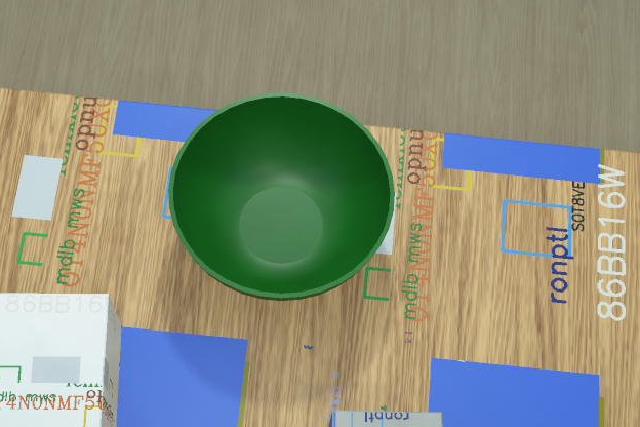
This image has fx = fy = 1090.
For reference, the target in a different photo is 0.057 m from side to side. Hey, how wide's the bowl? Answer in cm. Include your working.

Distance from the camera ≈ 70.6 cm
Edges: (205, 119), (357, 271)
Apparent size = √((357 − 205)² + (271 − 119)²) = 215 px
Real size = distance from the camera × apparent size / focal length = 70.6 × 215 / 1090 = 13.9 cm
